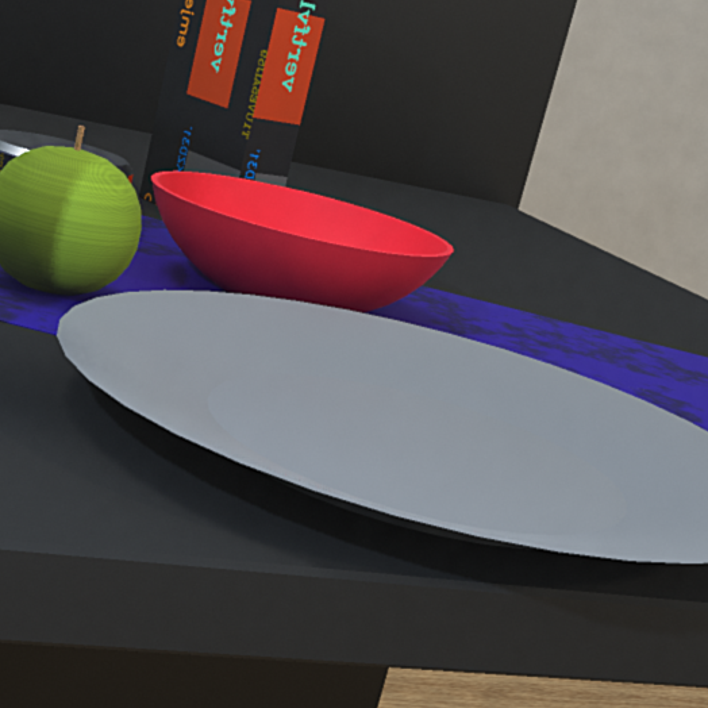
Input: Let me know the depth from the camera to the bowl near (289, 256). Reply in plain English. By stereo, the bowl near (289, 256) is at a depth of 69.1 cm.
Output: 69.1 cm from the camera.
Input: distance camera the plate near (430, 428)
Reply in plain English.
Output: 57.4 cm.
